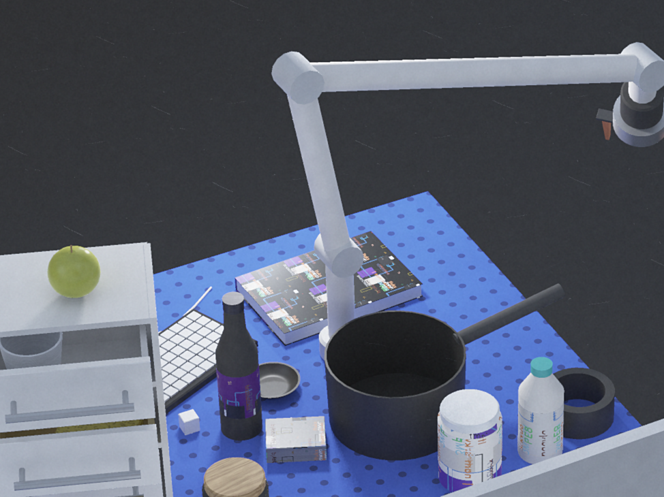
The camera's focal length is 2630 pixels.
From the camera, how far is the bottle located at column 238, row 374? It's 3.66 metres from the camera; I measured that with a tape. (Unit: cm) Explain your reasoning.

Depth = 366.0 cm (as stated)
There's nothing to calculate: the depth is 366.0 cm.
